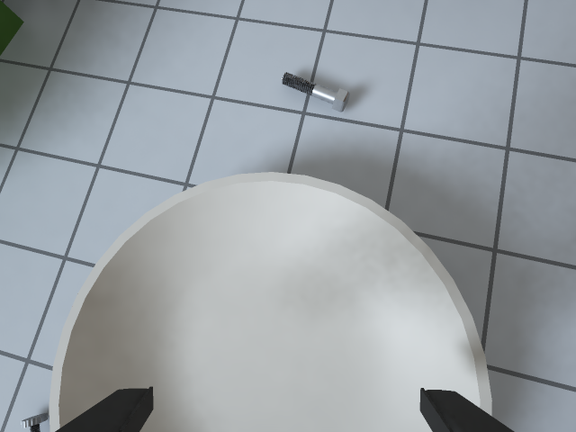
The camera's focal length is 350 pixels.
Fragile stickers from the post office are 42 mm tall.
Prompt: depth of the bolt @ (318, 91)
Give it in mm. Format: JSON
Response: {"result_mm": 134}

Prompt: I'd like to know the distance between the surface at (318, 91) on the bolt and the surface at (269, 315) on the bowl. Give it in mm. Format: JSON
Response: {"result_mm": 85}

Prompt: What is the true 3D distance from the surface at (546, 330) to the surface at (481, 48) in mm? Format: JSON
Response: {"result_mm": 107}

